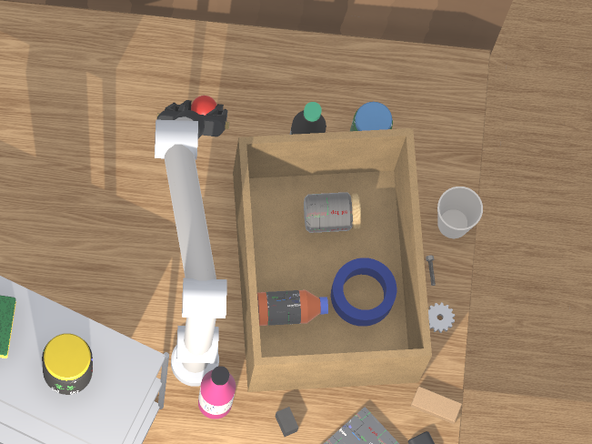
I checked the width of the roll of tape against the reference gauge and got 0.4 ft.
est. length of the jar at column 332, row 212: 0.4 ft
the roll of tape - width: 0.4 ft
